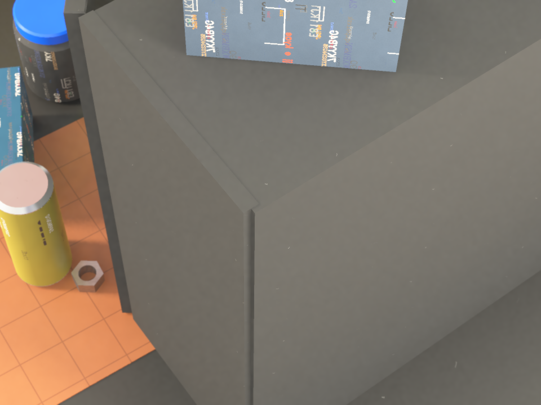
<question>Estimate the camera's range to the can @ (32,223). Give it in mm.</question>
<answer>997 millimeters.</answer>
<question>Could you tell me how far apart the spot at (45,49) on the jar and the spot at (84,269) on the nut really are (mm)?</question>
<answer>217 millimeters.</answer>
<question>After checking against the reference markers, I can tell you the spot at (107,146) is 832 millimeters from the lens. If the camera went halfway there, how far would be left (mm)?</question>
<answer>416 millimeters.</answer>
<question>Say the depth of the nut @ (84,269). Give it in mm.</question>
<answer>1095 millimeters.</answer>
